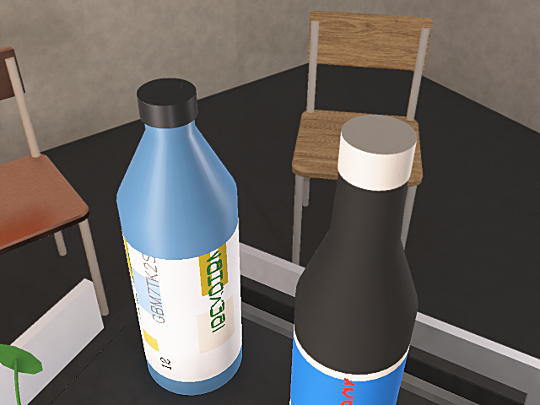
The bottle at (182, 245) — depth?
~329 mm.

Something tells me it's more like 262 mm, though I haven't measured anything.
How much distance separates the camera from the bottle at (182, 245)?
~329 mm.

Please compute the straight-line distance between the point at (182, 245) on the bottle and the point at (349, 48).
~1959 mm.

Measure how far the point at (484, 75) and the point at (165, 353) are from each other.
~3207 mm.

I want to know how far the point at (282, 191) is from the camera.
~2711 mm.

